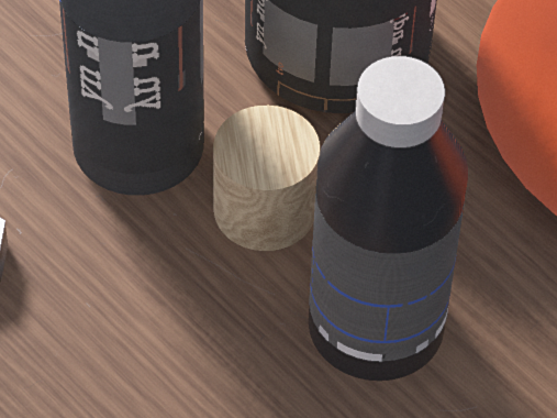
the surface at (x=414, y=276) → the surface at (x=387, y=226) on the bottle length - 0.04m
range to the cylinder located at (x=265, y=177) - 0.88m
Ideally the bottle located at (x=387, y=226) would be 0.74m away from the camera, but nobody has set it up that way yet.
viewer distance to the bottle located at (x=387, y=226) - 0.79m
